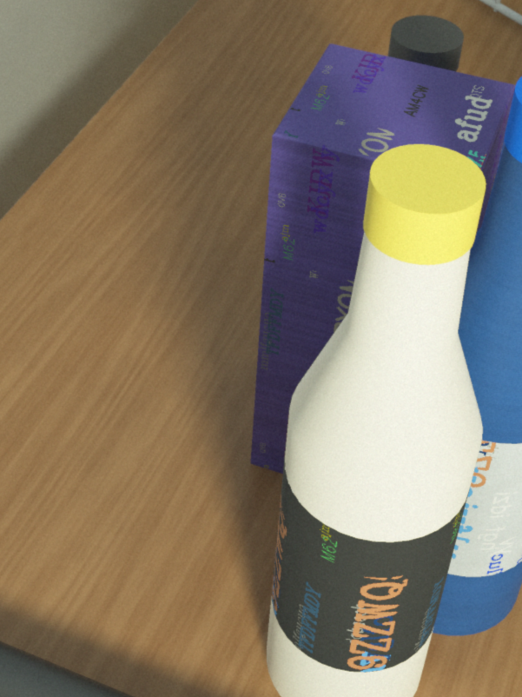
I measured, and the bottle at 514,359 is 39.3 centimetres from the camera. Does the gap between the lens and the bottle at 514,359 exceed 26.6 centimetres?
yes
